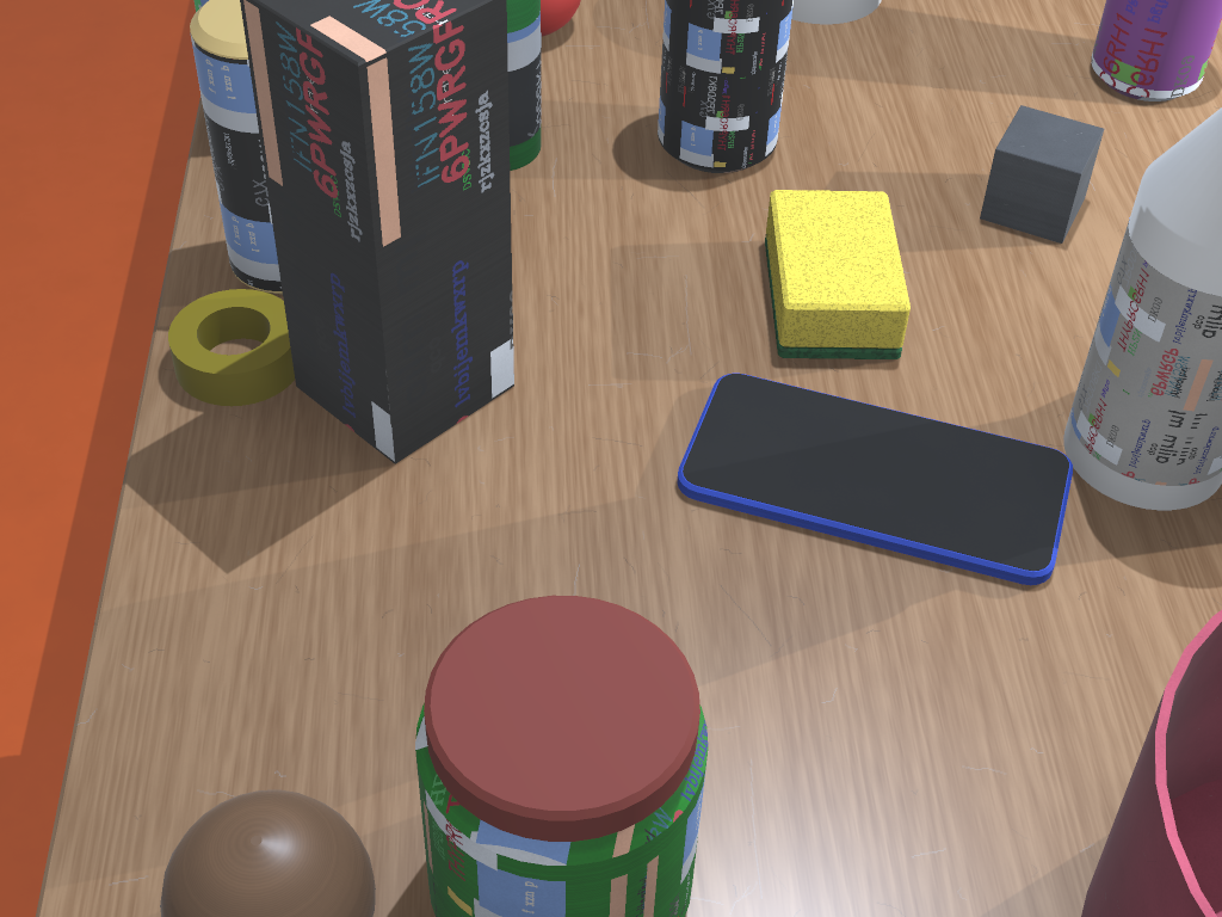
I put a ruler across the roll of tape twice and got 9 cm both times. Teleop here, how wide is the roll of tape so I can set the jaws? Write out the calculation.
Physical span = 9.0 cm, as given
No estimate is needed, so the answer is 9.0 cm.
